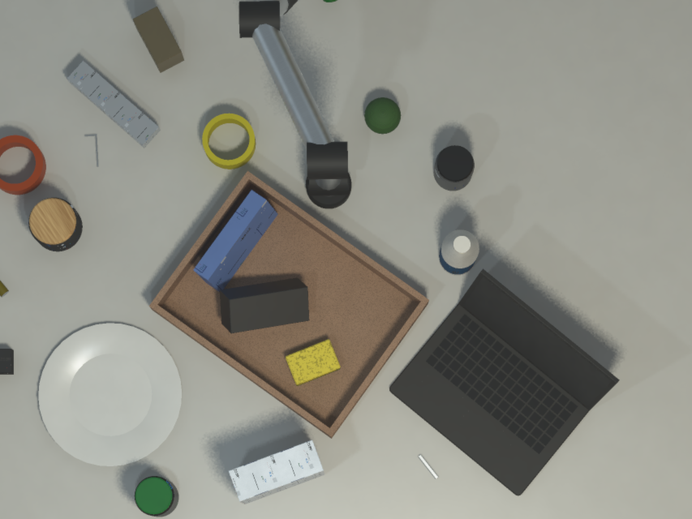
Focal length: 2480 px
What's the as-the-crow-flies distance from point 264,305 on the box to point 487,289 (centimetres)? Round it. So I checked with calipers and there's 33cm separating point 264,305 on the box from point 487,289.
33cm.

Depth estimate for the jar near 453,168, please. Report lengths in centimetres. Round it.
367cm.

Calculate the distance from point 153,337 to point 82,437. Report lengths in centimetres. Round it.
18cm.

